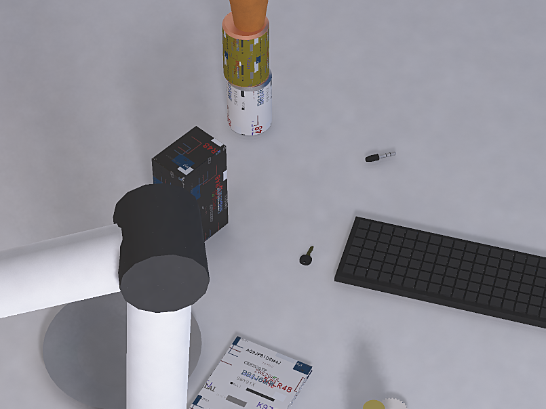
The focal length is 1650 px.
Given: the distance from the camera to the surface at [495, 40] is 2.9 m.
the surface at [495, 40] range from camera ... 2.9 m.
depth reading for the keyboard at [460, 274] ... 2.51 m.
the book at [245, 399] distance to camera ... 2.36 m.
